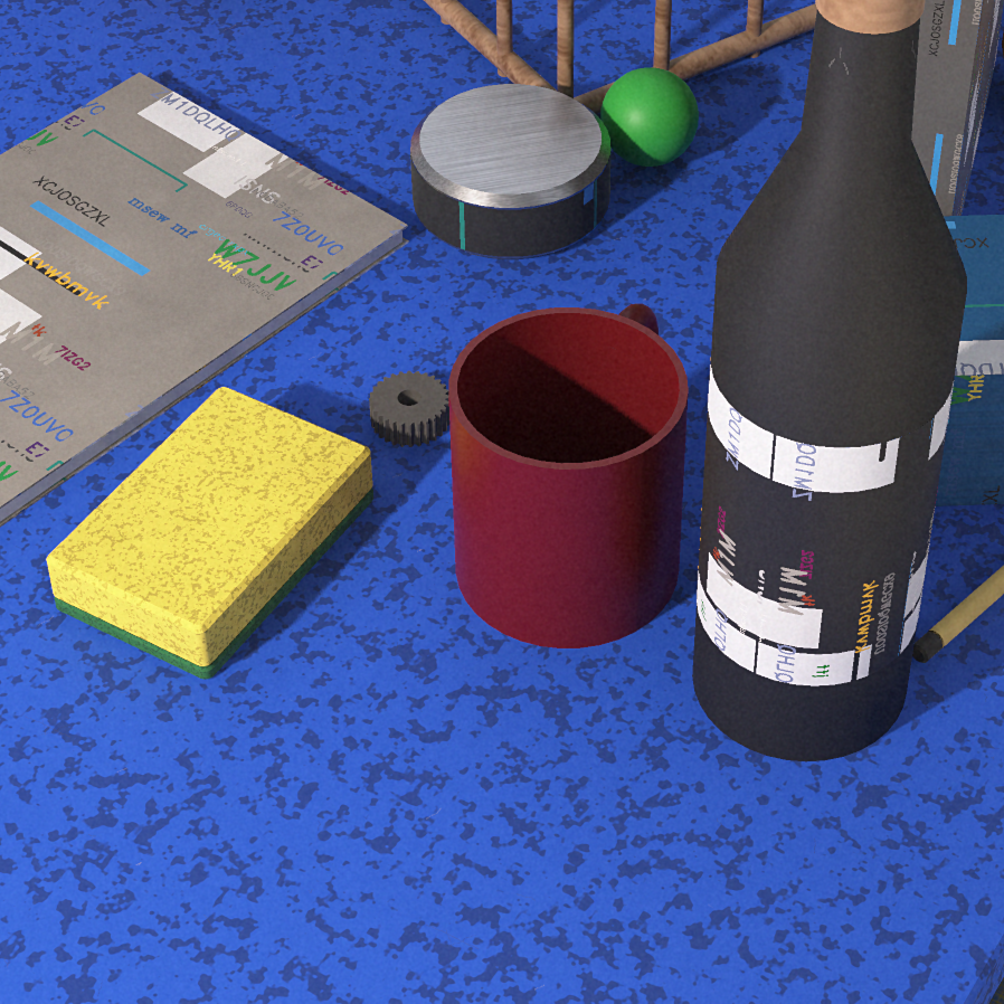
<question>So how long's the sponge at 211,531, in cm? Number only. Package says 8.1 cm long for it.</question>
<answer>8.1</answer>
